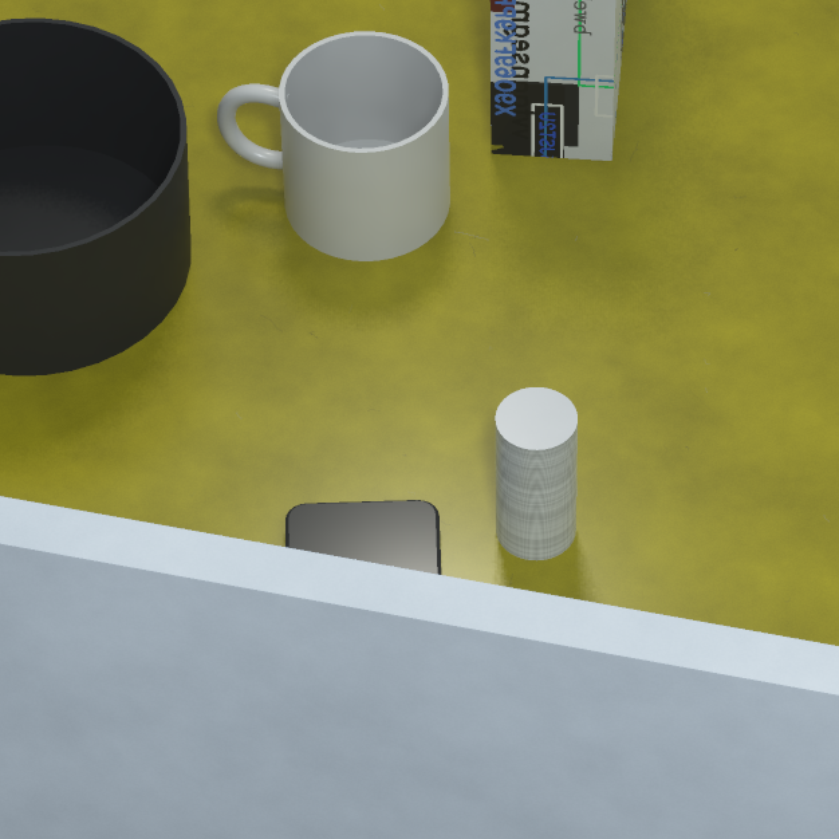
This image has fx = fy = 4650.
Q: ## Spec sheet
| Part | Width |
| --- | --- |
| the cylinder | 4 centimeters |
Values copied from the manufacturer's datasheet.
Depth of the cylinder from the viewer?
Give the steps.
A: True span = 4.0 cm (from the question)
Edges: (496, 473), (576, 473)
Apparent span = 576 − 496 = 80 px
Depth = focal length × true span / apparent span = 4650 × 4.0 / 80 = 232.5 cm
